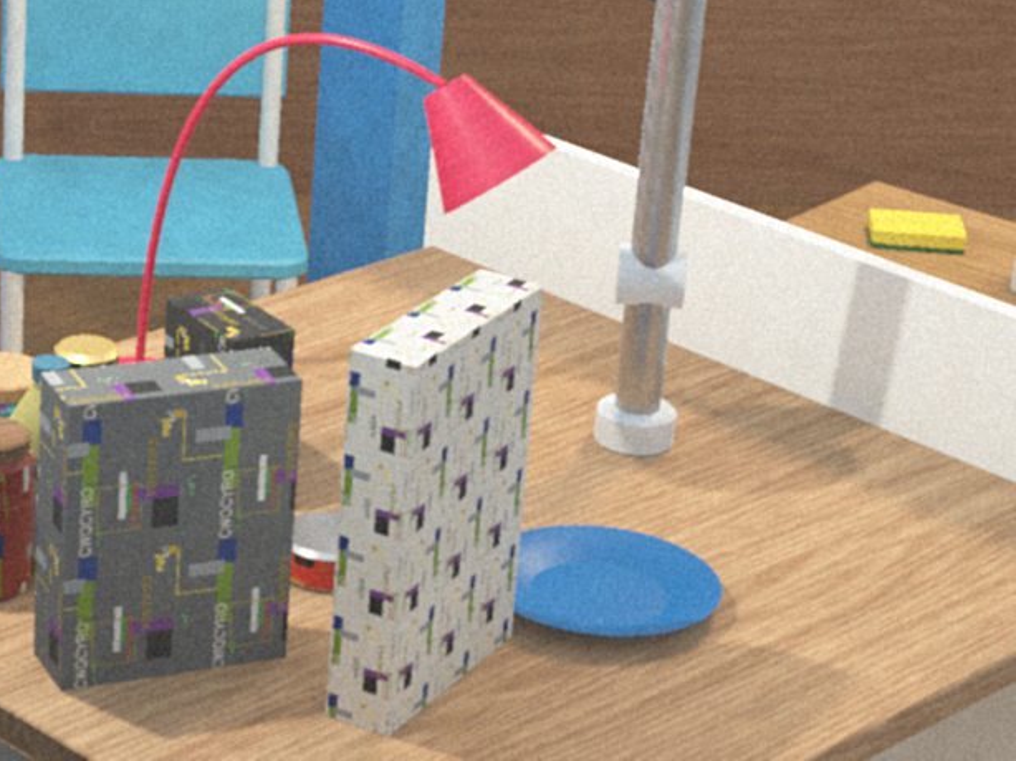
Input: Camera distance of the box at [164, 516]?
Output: around 241 cm
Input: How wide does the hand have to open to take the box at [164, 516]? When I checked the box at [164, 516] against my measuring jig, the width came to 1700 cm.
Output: Roughly 19 cm. The 1700 cm figure must have the wrong number or unit.
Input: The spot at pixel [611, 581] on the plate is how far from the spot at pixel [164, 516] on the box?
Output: around 42 cm
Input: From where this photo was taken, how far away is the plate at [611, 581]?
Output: around 265 cm
